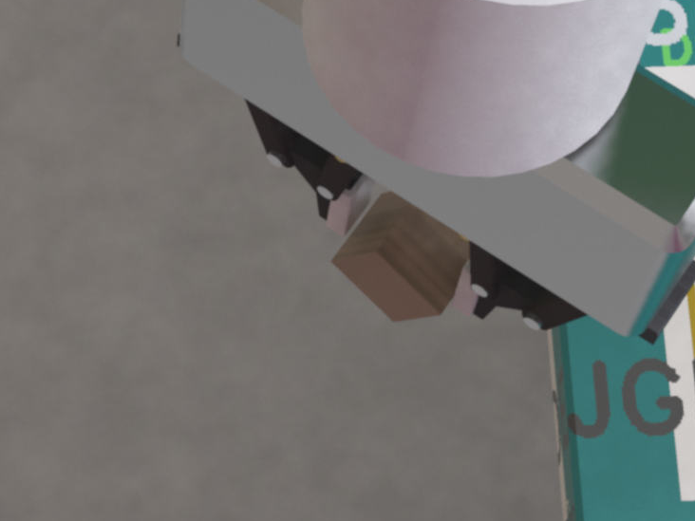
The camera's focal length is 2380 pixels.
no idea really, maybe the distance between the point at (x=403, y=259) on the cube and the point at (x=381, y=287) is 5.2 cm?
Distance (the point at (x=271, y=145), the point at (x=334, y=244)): 102.3 cm
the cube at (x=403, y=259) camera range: 58.9 cm
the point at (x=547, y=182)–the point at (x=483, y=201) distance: 2.6 cm
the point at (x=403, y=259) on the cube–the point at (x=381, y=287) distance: 1.4 cm
